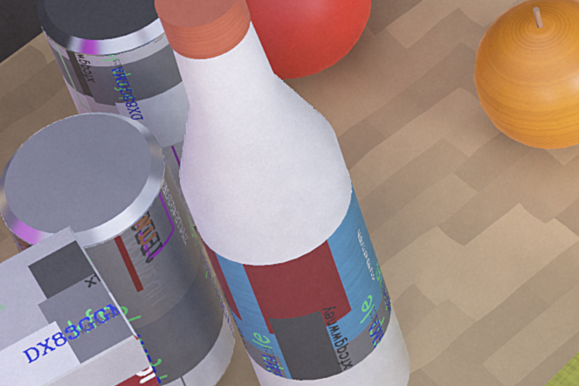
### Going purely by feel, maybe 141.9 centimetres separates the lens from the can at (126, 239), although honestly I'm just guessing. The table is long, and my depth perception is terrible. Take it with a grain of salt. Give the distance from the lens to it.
110.9 centimetres

